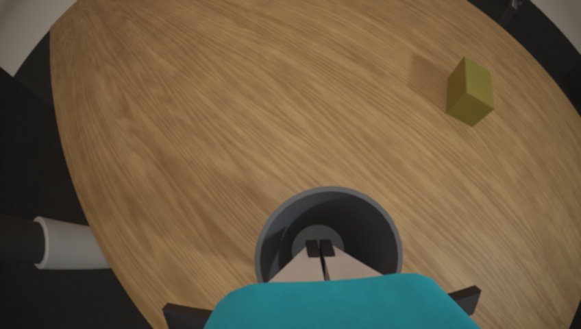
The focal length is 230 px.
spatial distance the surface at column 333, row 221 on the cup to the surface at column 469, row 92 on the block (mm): 218
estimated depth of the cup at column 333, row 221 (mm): 196
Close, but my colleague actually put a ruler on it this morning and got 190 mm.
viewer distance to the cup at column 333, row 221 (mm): 190
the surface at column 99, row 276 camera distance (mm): 440
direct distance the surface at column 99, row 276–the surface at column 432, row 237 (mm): 752
